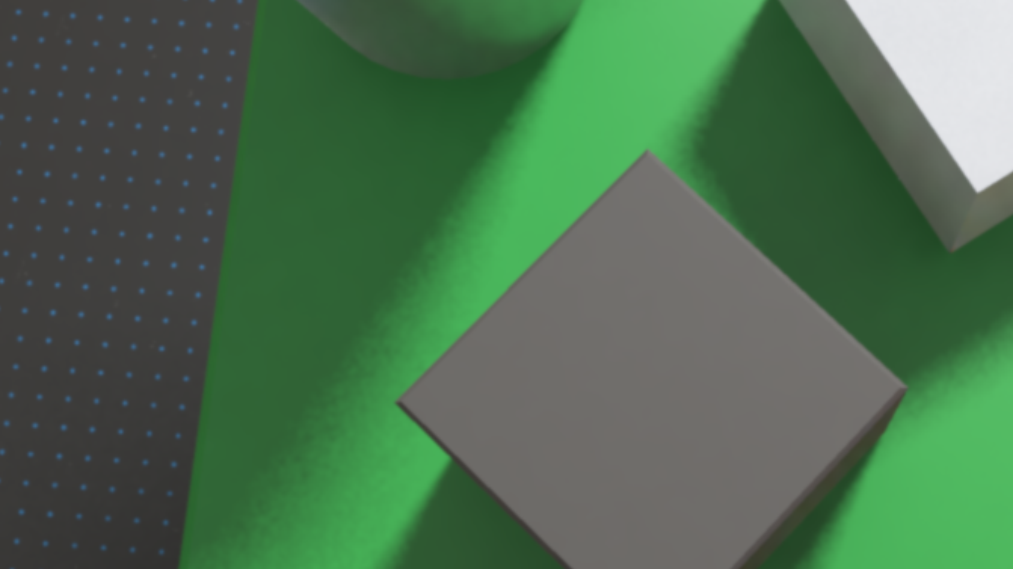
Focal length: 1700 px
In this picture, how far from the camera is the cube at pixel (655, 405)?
about 209 mm
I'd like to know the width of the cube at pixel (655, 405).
about 46 mm
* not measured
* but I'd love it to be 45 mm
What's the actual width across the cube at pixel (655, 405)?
about 46 mm
